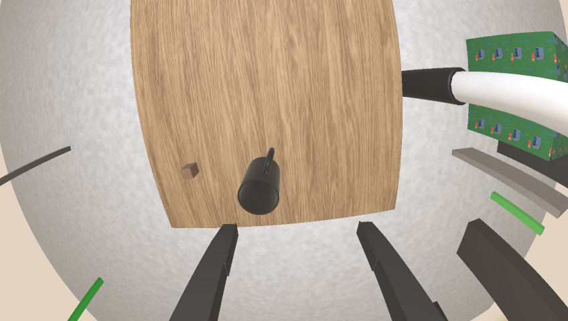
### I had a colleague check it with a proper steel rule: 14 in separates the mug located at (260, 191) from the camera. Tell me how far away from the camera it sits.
14 in

